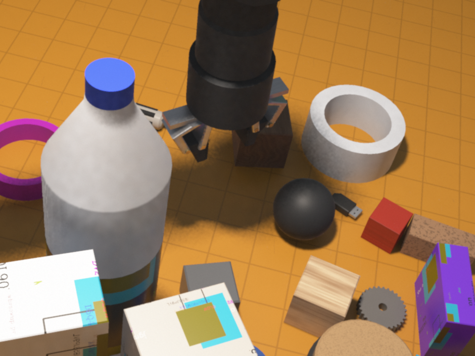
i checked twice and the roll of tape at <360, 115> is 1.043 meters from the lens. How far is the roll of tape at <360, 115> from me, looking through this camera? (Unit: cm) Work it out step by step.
Distance = 104.3 cm (your figure)
So the depth is 104.3 cm.
